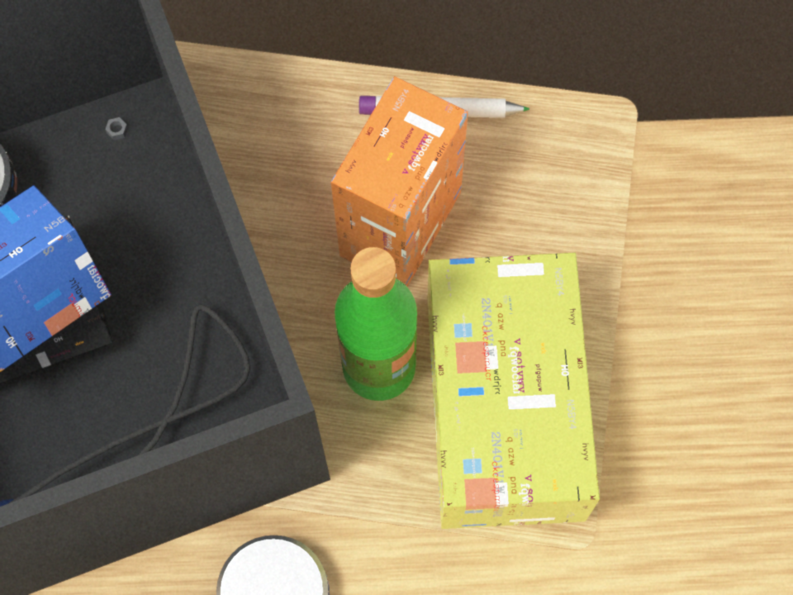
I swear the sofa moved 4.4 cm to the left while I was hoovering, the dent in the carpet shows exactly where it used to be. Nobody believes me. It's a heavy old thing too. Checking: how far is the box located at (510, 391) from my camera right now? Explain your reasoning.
Actual size ≈ 20.6 cm
Opposite edges: (504, 256), (521, 524)
Apparent size = sqrt((521 - 504)^2 + (524 - 256)^2) = 269 px
Focal length ≈ 1480 px
Distance = focal length * actual size / apparent size = 1480 * 20.6 / 269 = 113.3 cm
